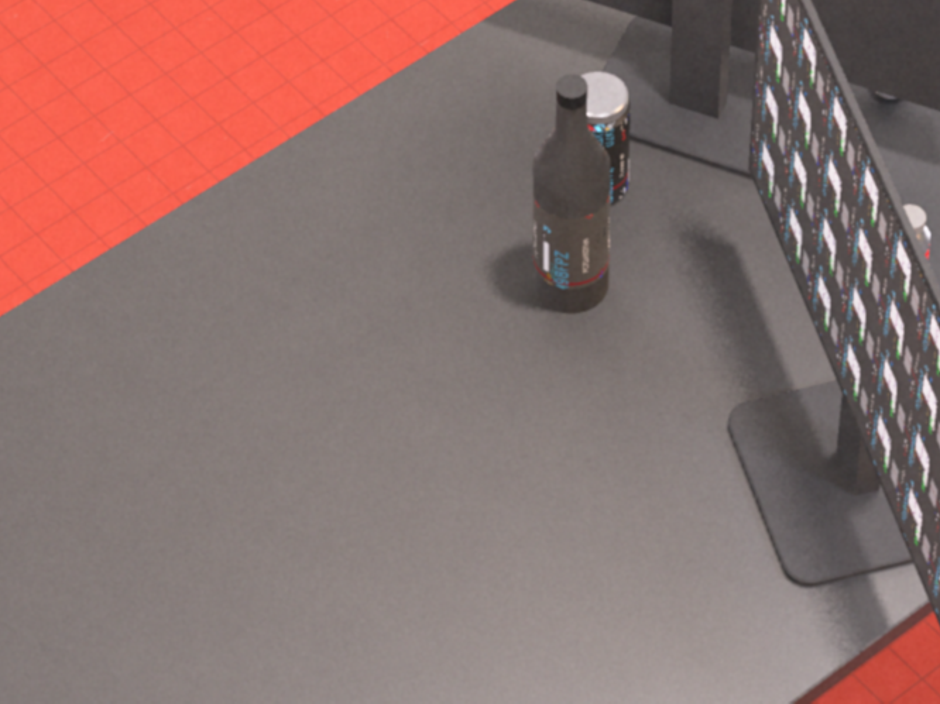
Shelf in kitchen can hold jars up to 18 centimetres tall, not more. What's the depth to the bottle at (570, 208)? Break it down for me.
True span ≈ 7.4 cm
Endpoints: (532, 193), (609, 193)
Apparent span = 609 - 532 = 77 px
Focal length ≈ 3700 px
Depth = focal length * true span / apparent span = 3700 * 7.4 / 77 = 355.6 cm
